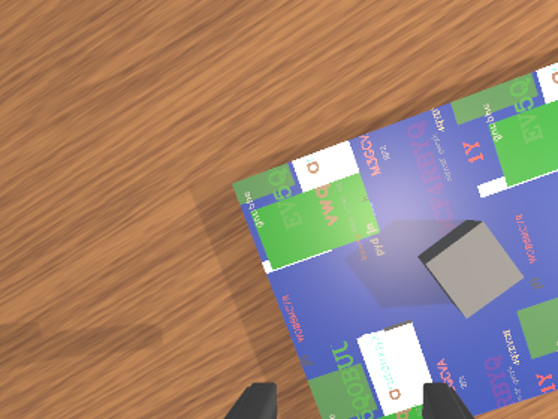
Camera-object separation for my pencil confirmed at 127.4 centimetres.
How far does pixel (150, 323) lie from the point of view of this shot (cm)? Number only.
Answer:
25.6
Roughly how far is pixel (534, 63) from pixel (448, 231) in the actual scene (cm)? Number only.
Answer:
10.2
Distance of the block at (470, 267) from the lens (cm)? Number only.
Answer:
16.7
